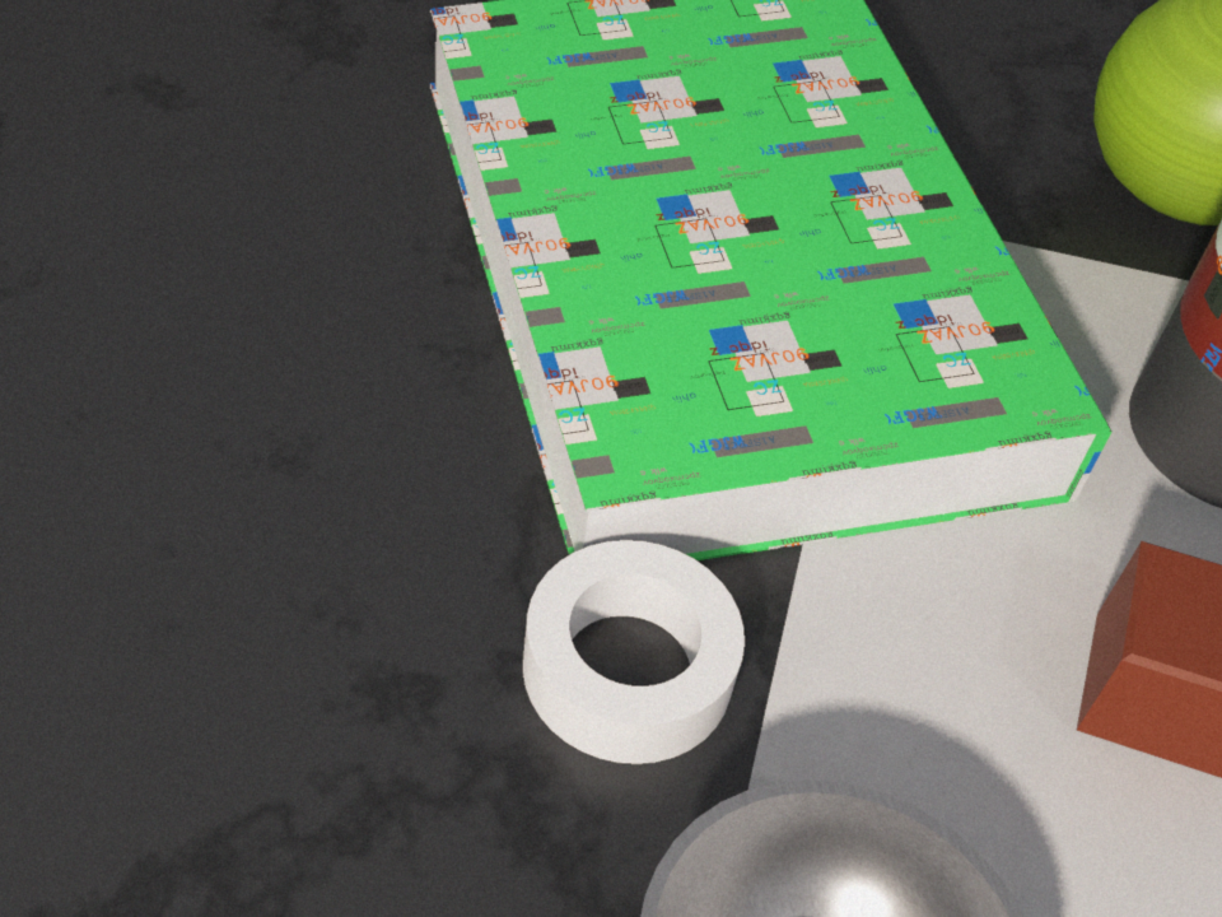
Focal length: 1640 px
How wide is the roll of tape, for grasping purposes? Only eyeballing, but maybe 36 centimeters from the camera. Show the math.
Distance ≈ 39.4 cm
Edge pixels: (527, 625), (735, 677)
Size in pixels = sqrt((735 - 527)^2 + (677 - 625)^2) = 214 px
Actual size = distance * size in pixels / focal length = 39.4 * 214 / 1640 = 5.1 cm
